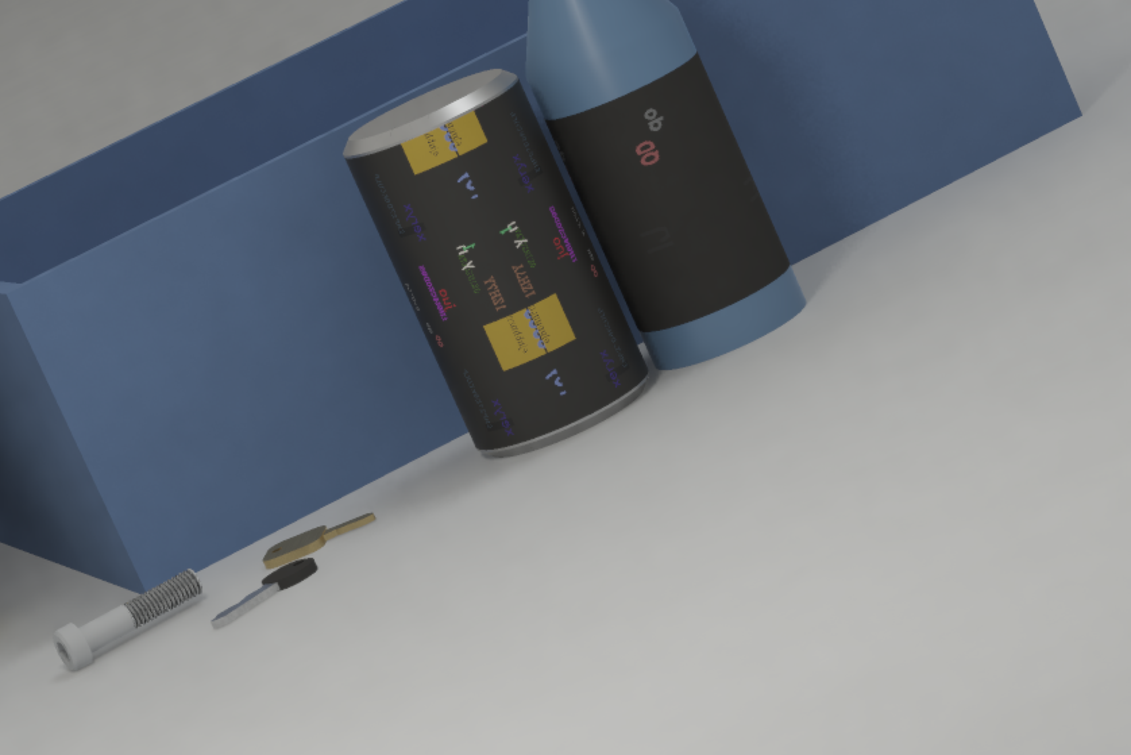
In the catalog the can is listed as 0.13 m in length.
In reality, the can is 0.07 m wide.
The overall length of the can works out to 0.13 m.
